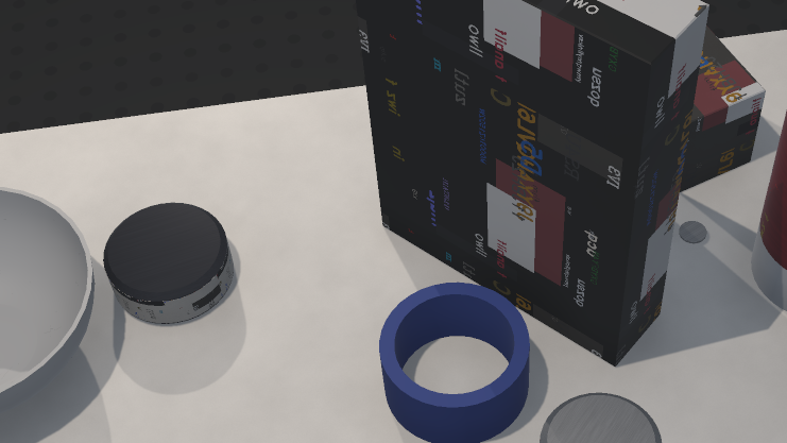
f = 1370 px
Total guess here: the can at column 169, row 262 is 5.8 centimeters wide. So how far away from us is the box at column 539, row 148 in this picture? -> About 78.8 centimeters.
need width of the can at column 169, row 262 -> About 8.3 centimeters.
